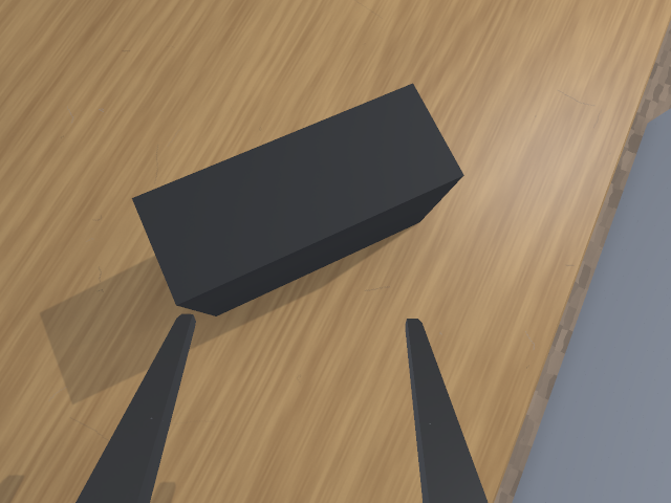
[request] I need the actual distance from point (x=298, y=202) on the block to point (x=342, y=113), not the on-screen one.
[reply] About 4.3 cm, straight-line.
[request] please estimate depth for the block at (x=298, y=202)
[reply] That's 17.4 cm.
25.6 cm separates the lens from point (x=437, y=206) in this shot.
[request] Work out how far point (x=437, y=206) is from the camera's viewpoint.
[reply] From what you told me, 25.6 cm.
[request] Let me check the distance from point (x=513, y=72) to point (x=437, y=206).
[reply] I get 10.4 cm.
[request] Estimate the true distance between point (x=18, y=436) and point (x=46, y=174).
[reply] 13.8 cm
